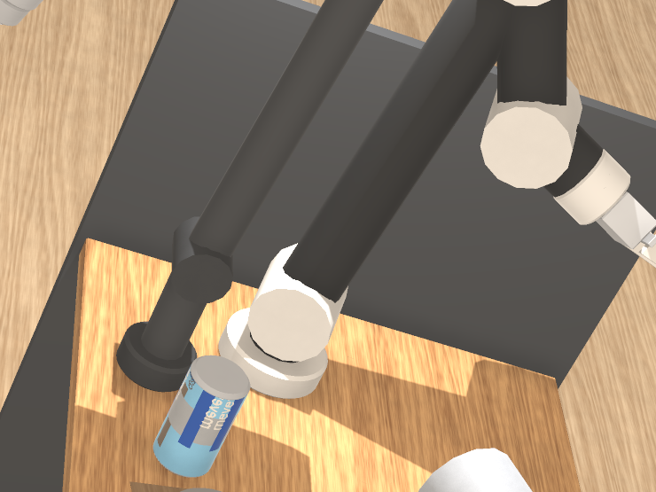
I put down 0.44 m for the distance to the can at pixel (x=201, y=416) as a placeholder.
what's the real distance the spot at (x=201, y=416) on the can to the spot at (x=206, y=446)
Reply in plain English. Straight-line distance, the spot at (x=201, y=416) on the can to the spot at (x=206, y=446): 0.04 m.
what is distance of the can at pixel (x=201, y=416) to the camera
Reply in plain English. Measured from the camera, the can at pixel (x=201, y=416) is 2.14 m away.
